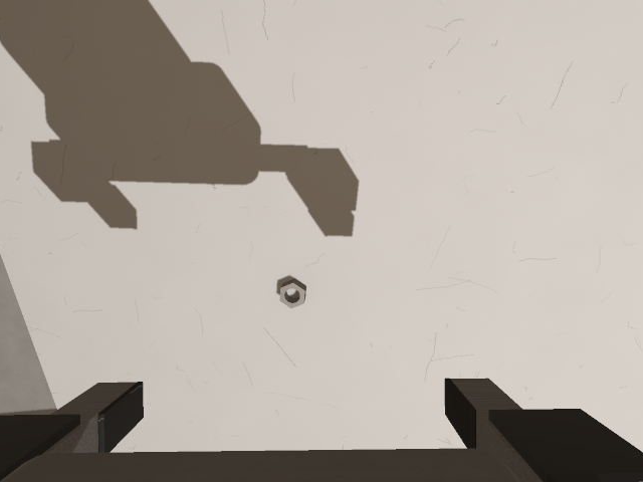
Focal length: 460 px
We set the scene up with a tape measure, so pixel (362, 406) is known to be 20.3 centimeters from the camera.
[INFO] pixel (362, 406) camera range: 20.3 centimeters
